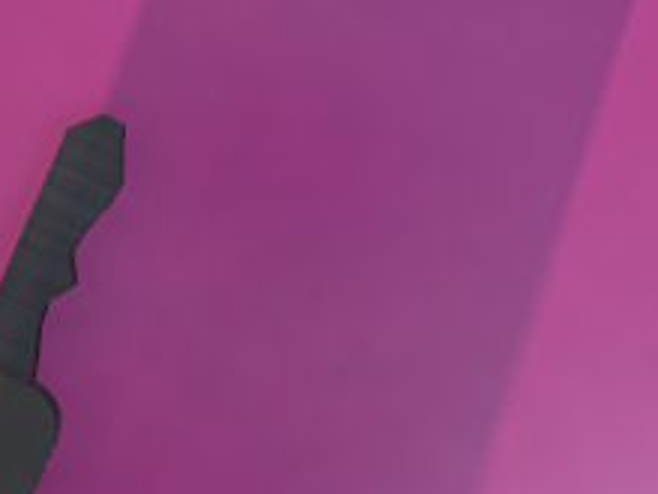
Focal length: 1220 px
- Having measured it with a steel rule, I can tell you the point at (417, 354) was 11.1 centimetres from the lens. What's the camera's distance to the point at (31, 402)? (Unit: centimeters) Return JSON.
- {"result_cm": 10.7}
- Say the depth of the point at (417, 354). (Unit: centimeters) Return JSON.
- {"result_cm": 11.1}
